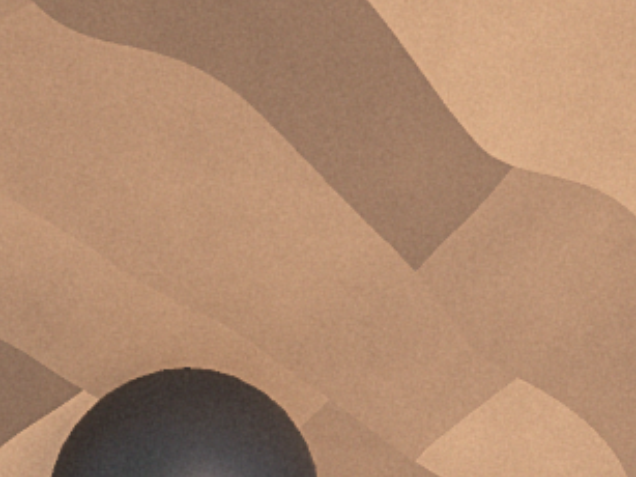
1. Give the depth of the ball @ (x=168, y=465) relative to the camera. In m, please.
0.13m
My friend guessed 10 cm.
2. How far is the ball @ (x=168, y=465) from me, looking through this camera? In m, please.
0.13m
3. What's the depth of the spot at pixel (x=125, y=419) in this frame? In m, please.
0.139m
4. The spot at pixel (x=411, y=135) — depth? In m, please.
0.168m
